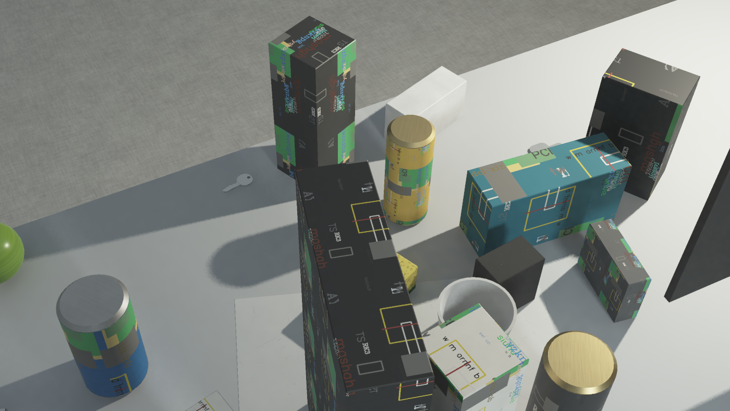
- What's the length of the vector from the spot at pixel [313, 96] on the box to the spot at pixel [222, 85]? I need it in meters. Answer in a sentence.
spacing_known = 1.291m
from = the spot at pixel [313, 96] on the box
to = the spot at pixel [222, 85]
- I get 1.291m.
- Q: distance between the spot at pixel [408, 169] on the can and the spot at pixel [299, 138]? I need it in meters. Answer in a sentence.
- I get 0.142m.
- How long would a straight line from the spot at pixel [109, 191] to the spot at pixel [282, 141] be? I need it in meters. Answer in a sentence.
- It comes to 1.012m.
